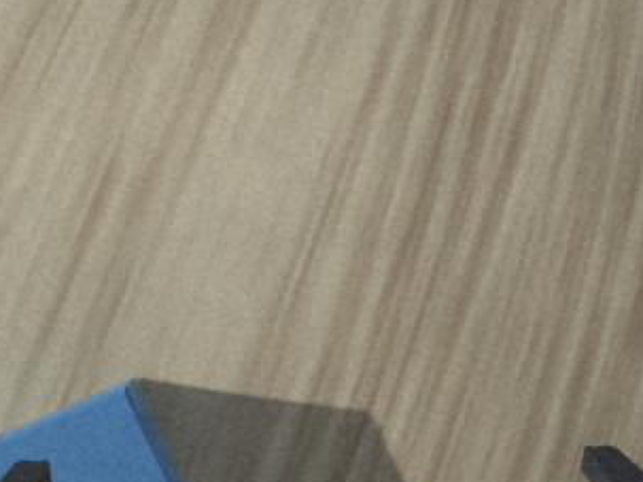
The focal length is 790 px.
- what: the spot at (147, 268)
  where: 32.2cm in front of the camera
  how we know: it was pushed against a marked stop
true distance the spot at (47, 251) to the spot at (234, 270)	7.9cm
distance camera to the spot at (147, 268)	32.2cm
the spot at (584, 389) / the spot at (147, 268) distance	20.7cm
